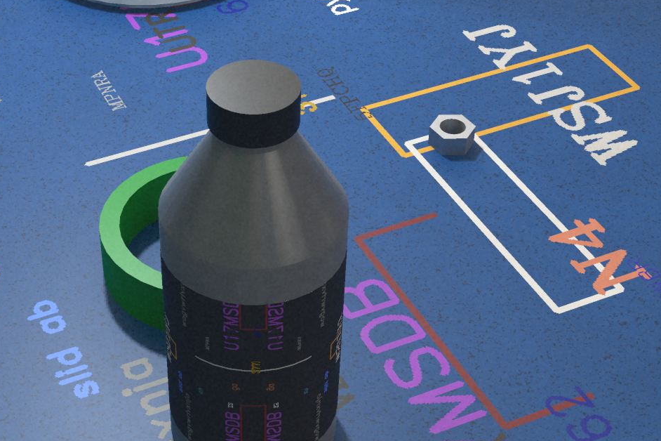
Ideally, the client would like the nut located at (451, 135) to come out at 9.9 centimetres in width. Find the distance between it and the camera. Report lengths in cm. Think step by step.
Real span ≈ 2.2 cm
Opposite edges: (429, 134), (474, 134)
Span in the image = 474 - 429 = 45 px
Focal length ≈ 1390 px
Depth = focal length * real span / span in the image = 1390 * 2.2 / 45 = 68.0 cm
